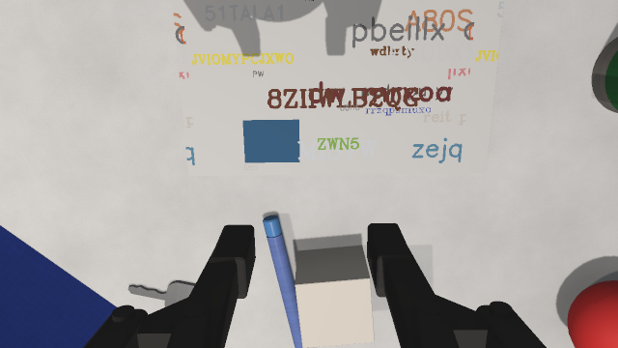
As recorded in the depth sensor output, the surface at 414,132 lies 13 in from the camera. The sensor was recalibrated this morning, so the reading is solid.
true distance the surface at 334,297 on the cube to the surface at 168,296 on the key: 5 in.
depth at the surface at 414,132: 13 in.
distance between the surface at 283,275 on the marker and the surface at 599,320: 9 in.
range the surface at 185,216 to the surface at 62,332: 58 in.
